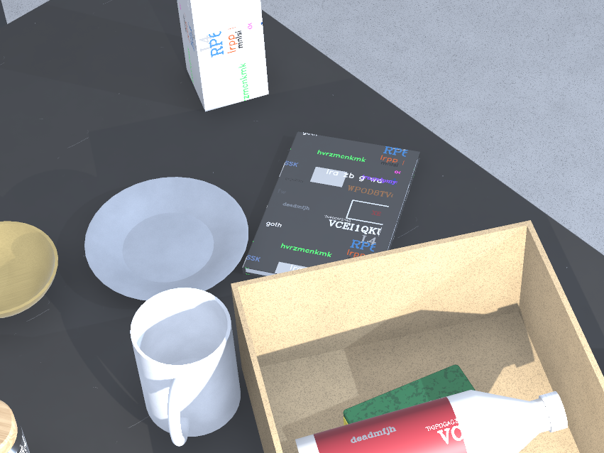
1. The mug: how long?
Roughly 5.1 inches.
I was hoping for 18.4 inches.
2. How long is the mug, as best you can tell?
Roughly 5.1 inches.
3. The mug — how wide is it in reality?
Roughly 3.3 inches.
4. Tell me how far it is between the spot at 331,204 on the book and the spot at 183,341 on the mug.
Roughly 8.8 inches.
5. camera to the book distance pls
Roughly 56.7 inches.
